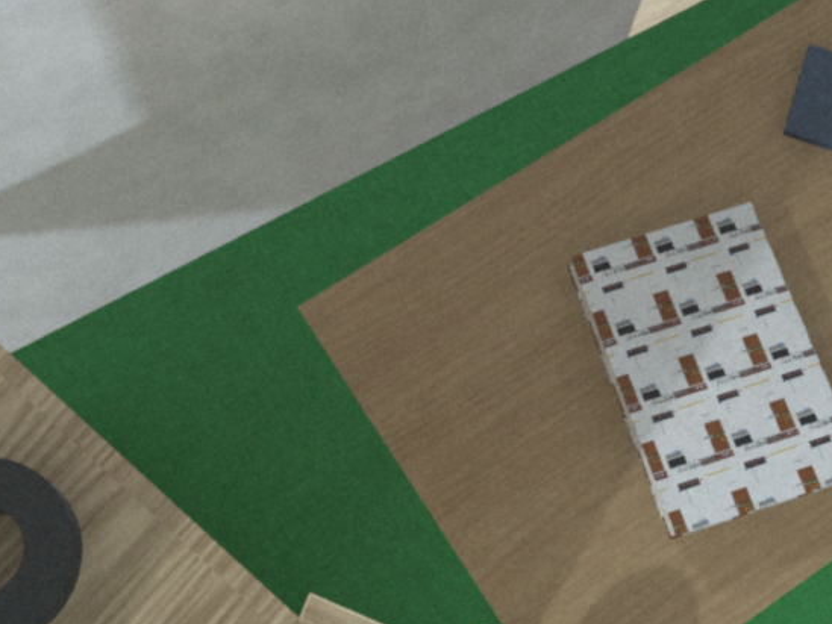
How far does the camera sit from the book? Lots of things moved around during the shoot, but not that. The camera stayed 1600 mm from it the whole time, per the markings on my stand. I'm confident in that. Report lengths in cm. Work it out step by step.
Distance ≈ 160.0 cm (as stated)
There's nothing to calculate: the depth is 160.0 cm.
